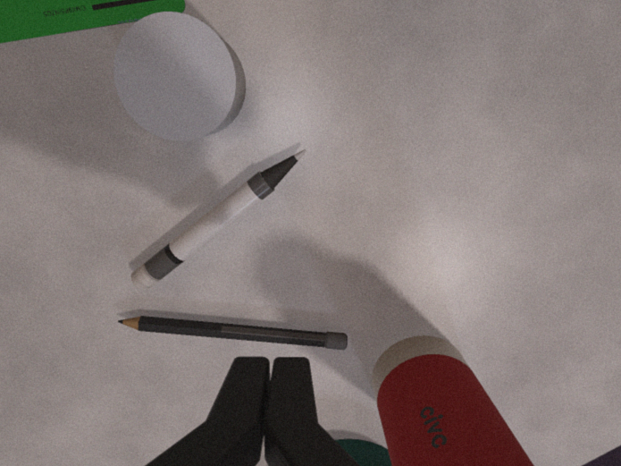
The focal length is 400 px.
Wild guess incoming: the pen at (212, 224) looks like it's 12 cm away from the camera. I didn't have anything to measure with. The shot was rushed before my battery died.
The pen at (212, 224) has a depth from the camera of 16 cm.
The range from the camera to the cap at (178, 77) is 13 cm.
